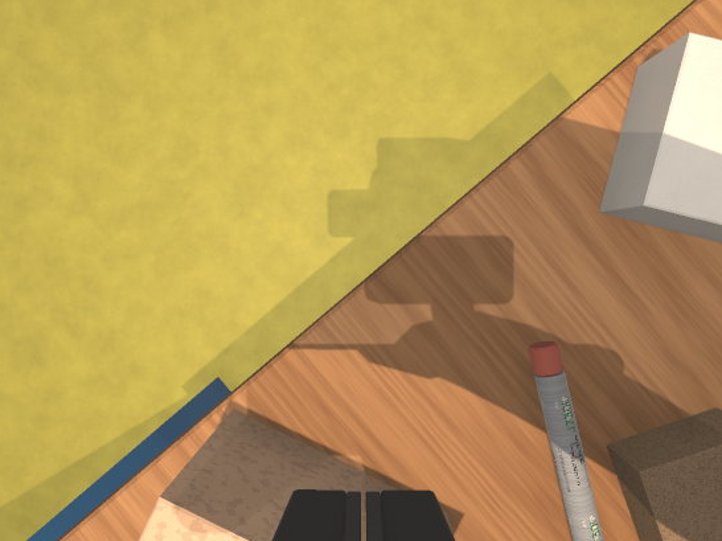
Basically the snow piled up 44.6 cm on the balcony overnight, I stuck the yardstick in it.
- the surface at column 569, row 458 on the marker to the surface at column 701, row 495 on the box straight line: 5.1 cm
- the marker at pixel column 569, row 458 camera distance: 23 cm
